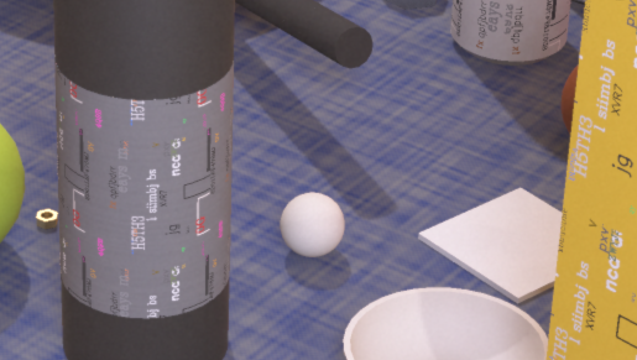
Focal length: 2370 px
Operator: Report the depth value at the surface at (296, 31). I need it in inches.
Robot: 48.6
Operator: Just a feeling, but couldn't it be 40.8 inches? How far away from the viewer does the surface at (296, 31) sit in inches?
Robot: 48.6
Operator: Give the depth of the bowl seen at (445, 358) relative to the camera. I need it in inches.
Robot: 42.6
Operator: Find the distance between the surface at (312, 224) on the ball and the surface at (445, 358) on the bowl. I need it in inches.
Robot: 4
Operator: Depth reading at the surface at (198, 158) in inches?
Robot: 39.6
